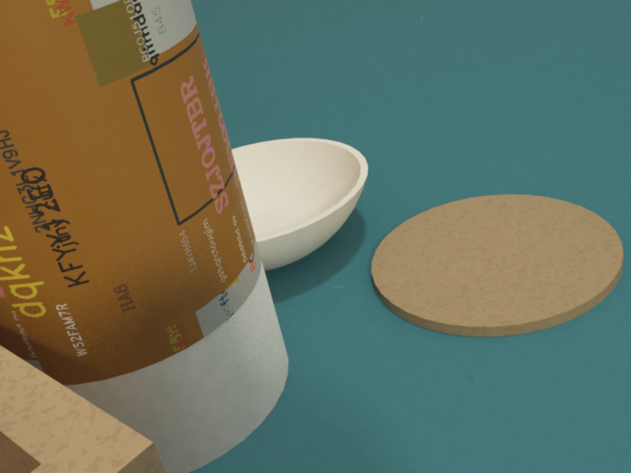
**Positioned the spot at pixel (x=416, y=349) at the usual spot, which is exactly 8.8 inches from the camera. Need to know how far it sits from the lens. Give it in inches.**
8.8 inches

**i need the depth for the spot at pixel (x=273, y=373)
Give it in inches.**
~8.4 inches

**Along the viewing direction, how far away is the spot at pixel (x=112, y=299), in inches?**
~6.7 inches

